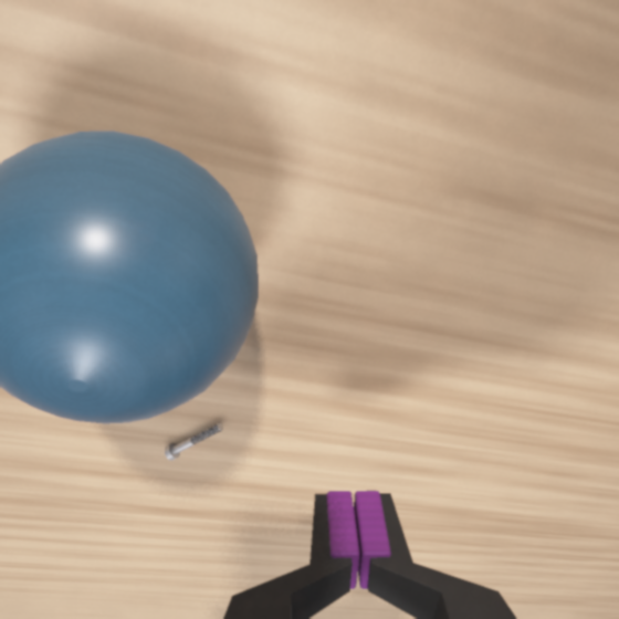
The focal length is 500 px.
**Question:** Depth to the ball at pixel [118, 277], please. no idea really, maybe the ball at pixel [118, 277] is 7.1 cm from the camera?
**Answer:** roughly 7.5 cm

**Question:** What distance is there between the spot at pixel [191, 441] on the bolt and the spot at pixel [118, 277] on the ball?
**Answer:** roughly 11.5 cm

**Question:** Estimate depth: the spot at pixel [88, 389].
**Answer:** roughly 8.1 cm

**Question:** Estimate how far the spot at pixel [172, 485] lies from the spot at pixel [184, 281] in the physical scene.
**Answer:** roughly 14.5 cm

